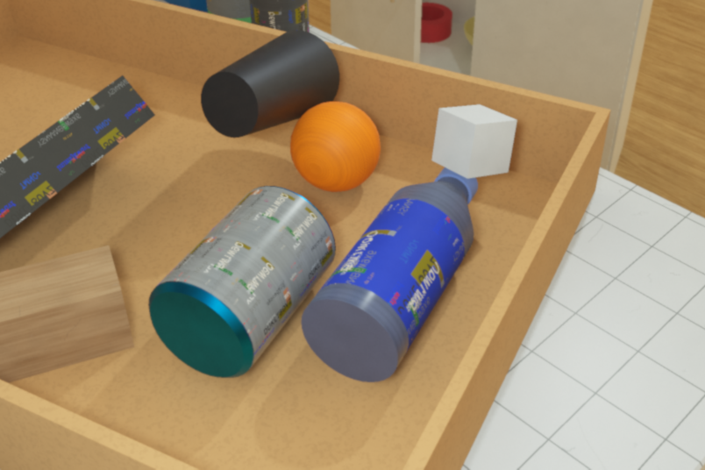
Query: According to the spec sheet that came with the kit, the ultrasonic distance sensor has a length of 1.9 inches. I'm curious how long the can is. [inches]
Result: 5
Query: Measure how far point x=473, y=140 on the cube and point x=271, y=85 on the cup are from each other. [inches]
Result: 5.8
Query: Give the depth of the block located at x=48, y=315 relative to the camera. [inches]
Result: 20.9
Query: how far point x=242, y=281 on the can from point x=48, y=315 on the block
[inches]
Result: 4.7
